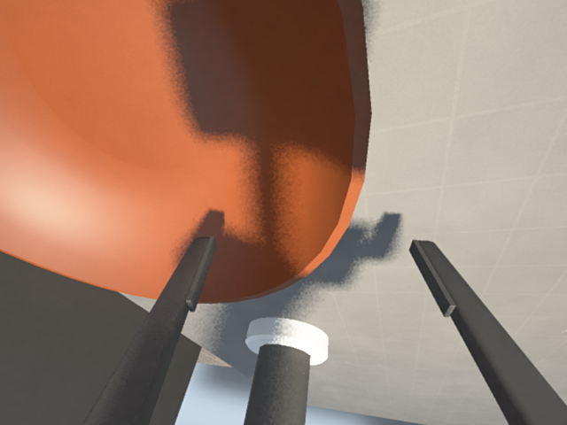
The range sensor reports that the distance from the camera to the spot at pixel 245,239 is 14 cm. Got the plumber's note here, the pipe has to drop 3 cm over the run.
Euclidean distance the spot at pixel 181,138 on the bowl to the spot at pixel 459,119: 12 cm
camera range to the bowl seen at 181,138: 13 cm
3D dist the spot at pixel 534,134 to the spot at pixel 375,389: 51 cm
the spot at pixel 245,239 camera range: 14 cm
